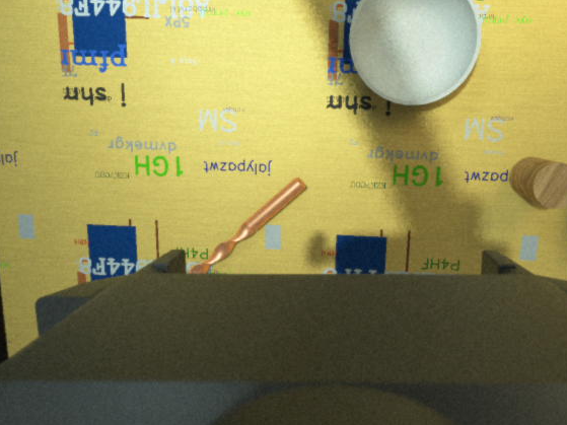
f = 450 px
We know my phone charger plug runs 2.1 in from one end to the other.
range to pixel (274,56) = 14.3 in
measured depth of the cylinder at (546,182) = 12.1 in
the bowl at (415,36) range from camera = 13.4 in
